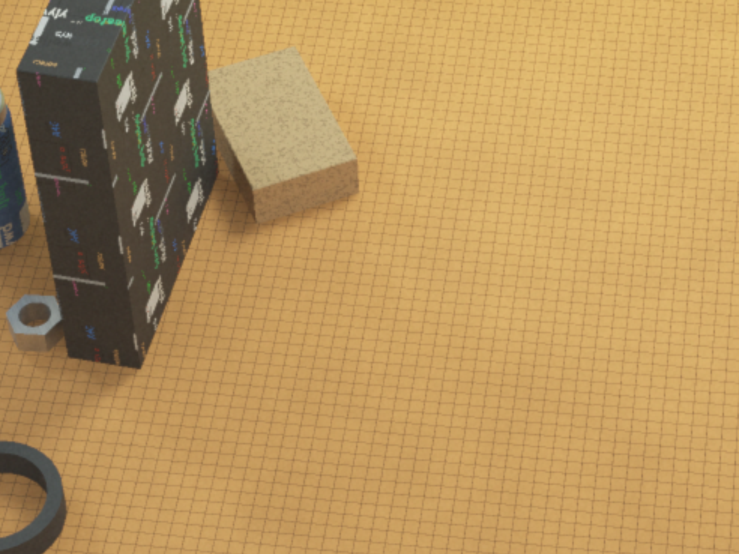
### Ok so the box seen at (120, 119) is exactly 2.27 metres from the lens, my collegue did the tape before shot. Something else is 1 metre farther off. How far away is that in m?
3.27 metres

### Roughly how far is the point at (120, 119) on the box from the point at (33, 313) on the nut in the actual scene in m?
0.31 metres

